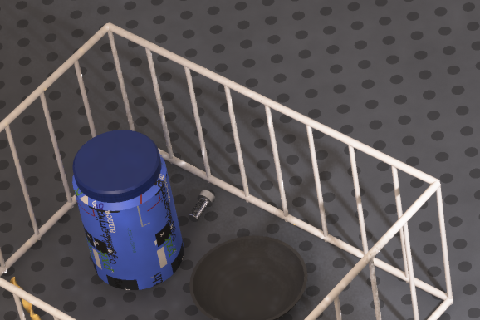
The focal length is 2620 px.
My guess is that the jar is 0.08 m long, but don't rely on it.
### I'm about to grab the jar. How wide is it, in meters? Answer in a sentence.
I'd put it at 0.08 m.

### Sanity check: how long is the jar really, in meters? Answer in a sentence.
I'd put the jar at 0.15 m.

